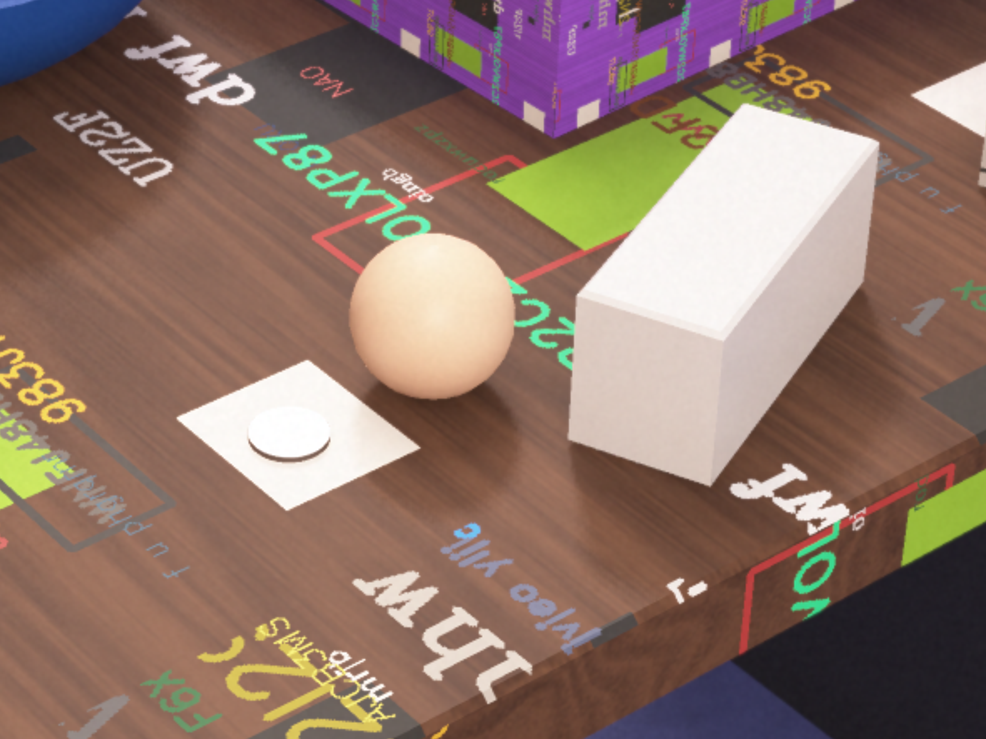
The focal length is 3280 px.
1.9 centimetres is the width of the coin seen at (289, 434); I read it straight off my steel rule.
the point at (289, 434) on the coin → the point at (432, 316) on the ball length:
4.4 centimetres.
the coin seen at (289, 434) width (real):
1.9 centimetres.
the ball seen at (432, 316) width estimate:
3.8 centimetres.
